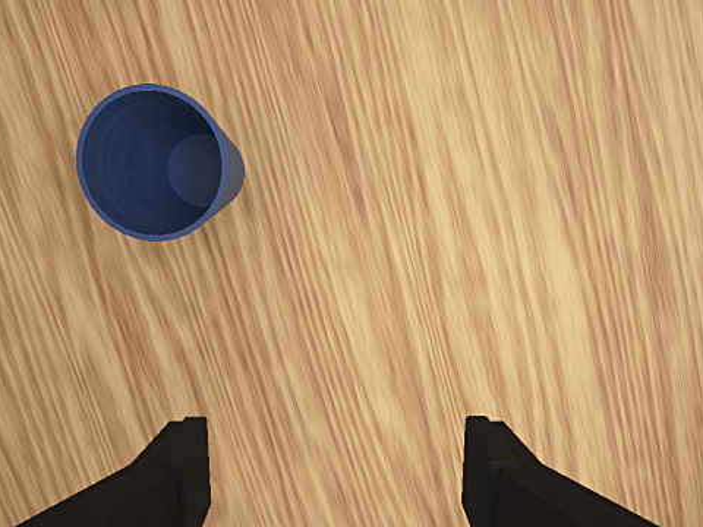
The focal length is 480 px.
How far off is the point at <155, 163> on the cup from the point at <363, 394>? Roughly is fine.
About 20 centimeters.
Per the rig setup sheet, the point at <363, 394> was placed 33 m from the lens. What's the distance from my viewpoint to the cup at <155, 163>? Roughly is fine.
About 29 centimeters.
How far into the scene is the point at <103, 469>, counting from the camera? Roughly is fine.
About 34 centimeters.
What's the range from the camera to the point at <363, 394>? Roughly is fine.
33 m can't be right. It looks like about 33 centimeters.
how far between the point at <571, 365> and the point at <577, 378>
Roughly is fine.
About 1 centimeter.
